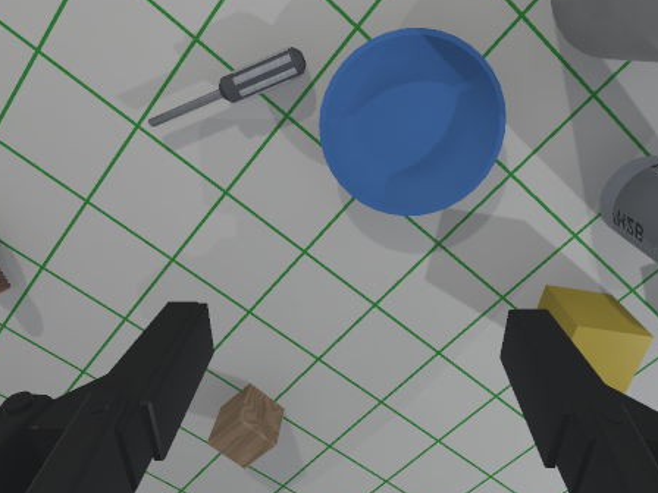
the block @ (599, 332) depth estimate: 0.234 m
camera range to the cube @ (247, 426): 0.297 m
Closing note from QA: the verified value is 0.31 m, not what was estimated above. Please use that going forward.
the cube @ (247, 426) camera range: 0.31 m
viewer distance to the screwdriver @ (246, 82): 0.231 m
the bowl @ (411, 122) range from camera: 0.243 m
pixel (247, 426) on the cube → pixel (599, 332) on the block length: 0.234 m
